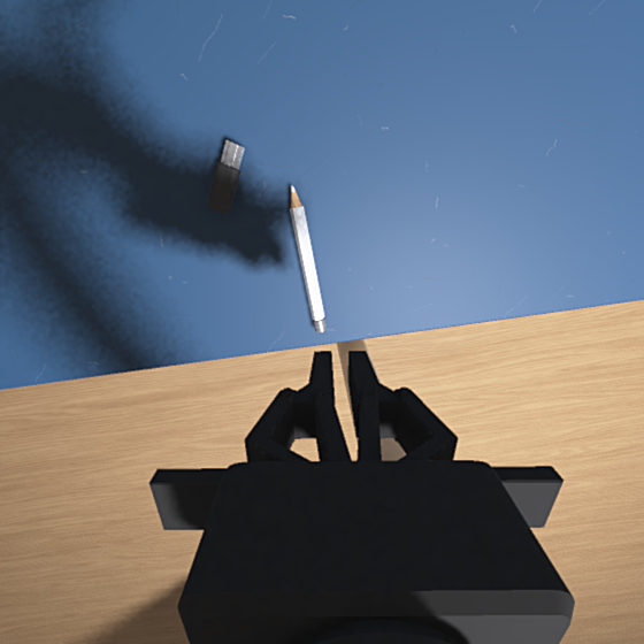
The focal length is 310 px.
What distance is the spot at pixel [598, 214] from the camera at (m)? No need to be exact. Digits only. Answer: 0.25
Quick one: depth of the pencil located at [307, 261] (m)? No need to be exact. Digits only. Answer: 0.24
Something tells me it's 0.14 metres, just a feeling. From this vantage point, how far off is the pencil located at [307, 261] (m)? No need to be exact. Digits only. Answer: 0.24
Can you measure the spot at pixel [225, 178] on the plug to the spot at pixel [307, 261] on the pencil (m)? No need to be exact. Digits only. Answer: 0.08
